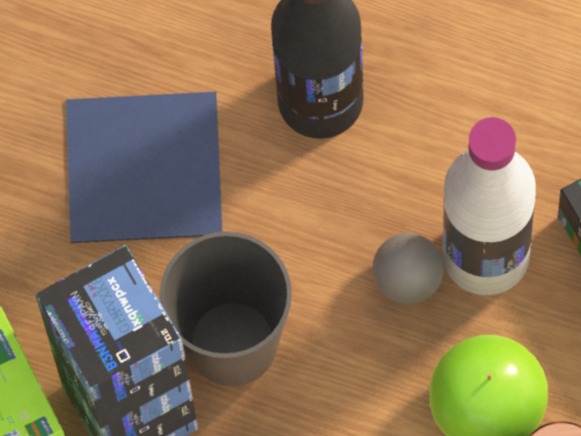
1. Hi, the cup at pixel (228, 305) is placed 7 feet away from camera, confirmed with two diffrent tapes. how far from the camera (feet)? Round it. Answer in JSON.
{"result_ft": 7}
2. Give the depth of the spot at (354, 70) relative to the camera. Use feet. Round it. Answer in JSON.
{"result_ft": 7}
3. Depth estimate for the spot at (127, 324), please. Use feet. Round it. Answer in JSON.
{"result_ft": 6}
